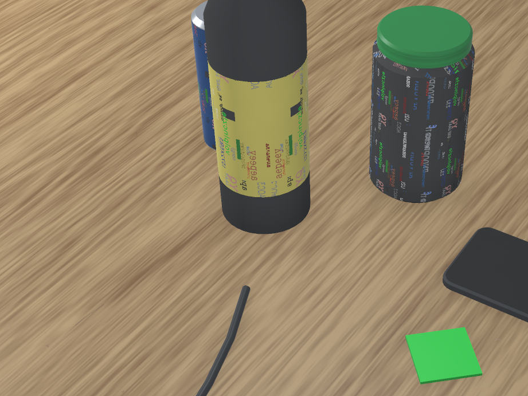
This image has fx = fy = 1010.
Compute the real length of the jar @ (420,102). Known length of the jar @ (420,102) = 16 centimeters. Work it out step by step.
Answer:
True span = 16.0 cm (as stated)
There's nothing to calculate: the length is 16.0 cm.
